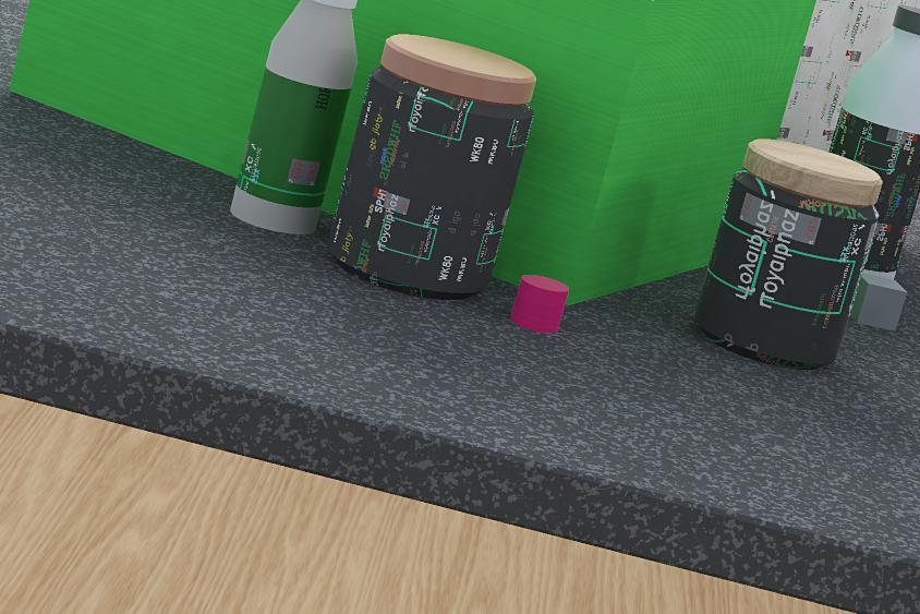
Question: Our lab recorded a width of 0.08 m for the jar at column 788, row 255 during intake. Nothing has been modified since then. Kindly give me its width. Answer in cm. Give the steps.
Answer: Actual size ≈ 8.0 cm (your figure)
No estimate is needed, so the answer is 8.0 cm.
